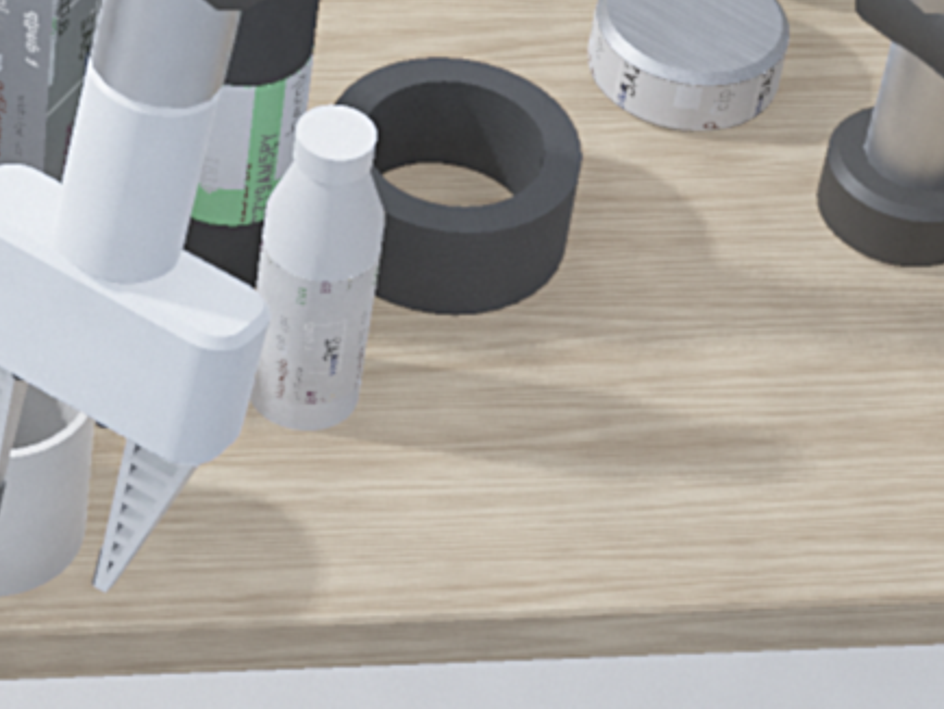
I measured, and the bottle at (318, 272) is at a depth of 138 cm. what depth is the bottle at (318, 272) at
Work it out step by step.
Depth ≈ 138.0 cm (as stated)
No estimate is needed, so the answer is 138.0 cm.
